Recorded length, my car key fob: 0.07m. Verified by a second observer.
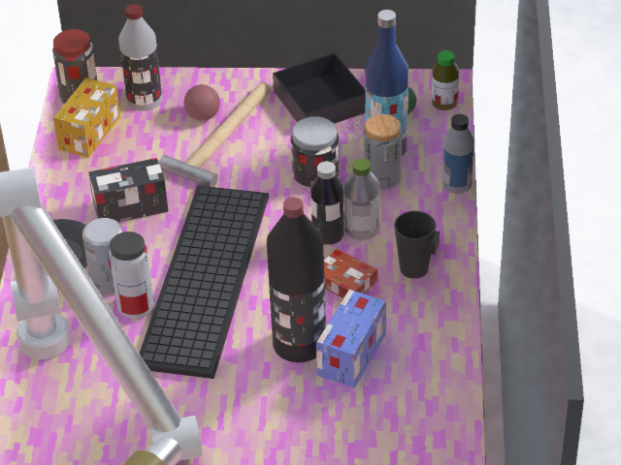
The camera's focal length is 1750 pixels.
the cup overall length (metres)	0.11
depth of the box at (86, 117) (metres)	3.16
